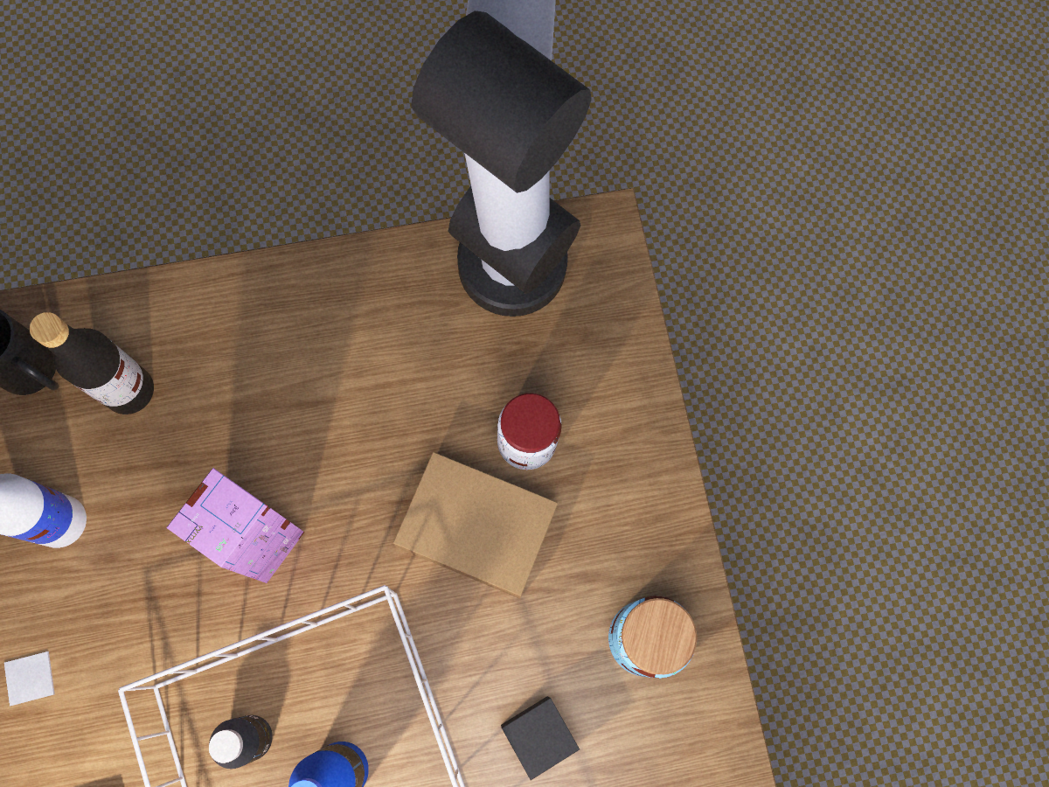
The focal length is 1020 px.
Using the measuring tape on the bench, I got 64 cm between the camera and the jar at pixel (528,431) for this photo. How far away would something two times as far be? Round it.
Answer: Going by the figure you gave, it's 128 cm.
